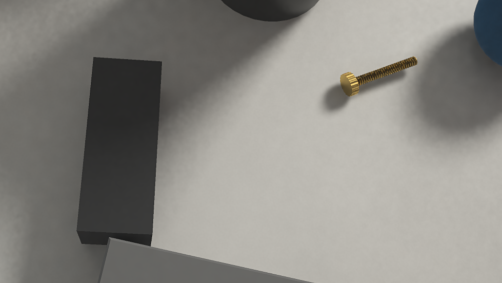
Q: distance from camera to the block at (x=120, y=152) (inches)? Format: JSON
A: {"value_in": 9.5}
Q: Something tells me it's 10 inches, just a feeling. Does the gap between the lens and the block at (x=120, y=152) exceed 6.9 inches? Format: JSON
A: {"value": true}
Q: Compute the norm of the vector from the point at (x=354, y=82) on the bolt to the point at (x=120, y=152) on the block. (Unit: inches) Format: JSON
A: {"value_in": 3.9}
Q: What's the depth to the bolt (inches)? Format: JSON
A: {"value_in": 10.9}
